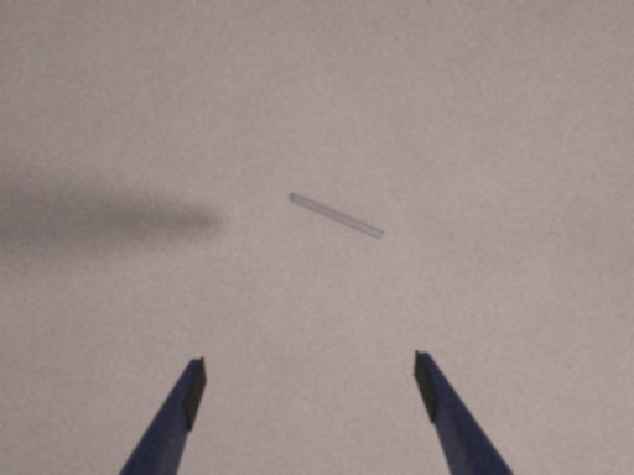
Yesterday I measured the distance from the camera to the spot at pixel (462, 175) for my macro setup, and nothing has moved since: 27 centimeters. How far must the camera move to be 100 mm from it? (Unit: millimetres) 170 mm
